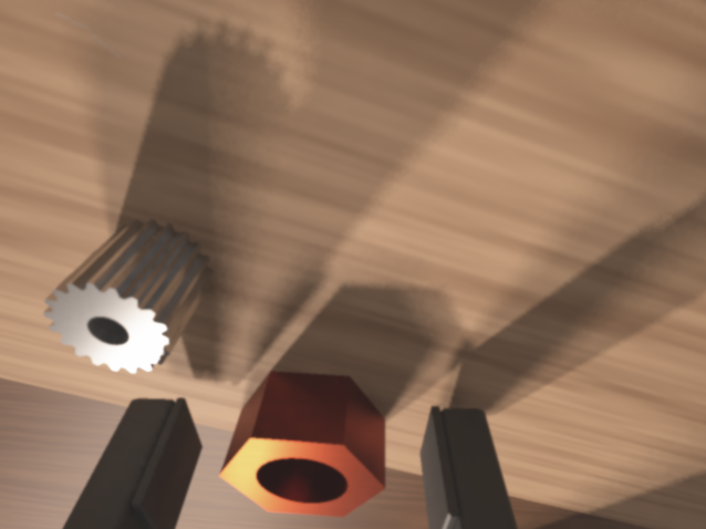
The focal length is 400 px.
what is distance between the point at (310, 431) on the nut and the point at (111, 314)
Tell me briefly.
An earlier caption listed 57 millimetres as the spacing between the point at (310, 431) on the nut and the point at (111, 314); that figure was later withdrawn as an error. Close to 52 millimetres.
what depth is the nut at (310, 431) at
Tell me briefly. 96 millimetres from the camera.
